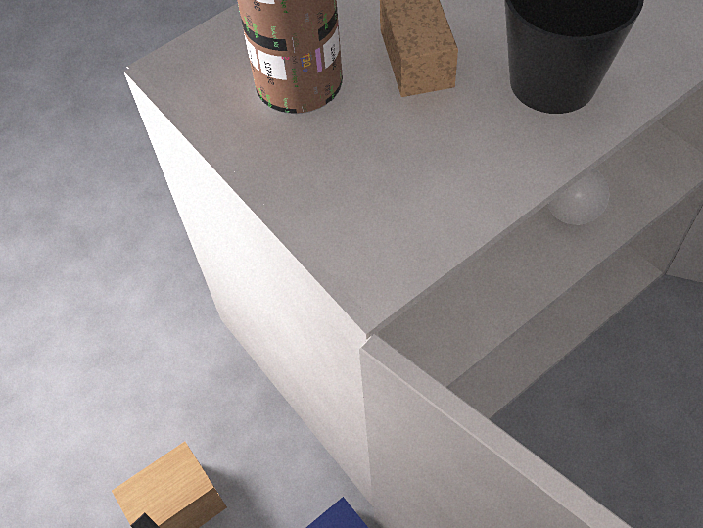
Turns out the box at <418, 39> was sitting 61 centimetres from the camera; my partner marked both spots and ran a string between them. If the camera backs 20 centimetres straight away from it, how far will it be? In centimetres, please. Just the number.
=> 81
